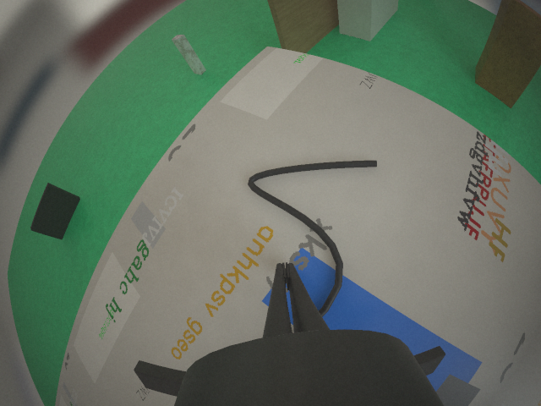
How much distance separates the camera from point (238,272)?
15.2 centimeters
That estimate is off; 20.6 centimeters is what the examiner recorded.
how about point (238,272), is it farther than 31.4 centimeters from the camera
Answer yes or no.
No
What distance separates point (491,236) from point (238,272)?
28 centimeters
